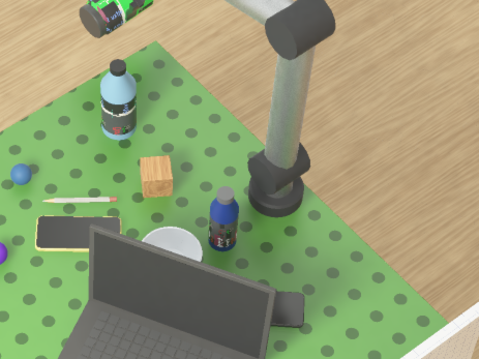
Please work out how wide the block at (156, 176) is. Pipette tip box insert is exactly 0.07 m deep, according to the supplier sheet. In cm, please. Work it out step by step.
Distance ≈ 284.9 cm
Edge pixels: (141, 177), (171, 175)
Span in the image = √((171 - 141)² + (177 - 175)²) = 30 px
Focal length ≈ 1580 px
Real span = distance · span in the image / focal length = 284.9 · 30 / 1580 = 5.4 cm
